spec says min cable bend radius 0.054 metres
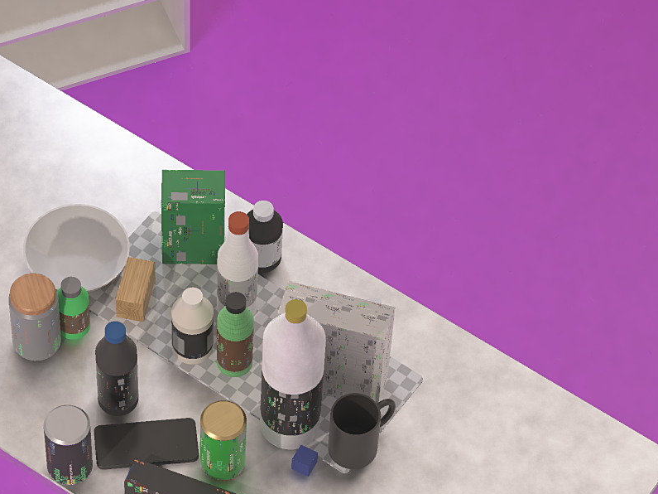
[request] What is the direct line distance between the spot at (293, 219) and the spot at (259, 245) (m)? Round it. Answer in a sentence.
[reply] Taking depth into account, the spot at (293, 219) and the spot at (259, 245) are 0.9 metres apart.
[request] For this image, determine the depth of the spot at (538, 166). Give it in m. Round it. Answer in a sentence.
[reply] The range from the camera to the spot at (538, 166) is 5.2 metres.
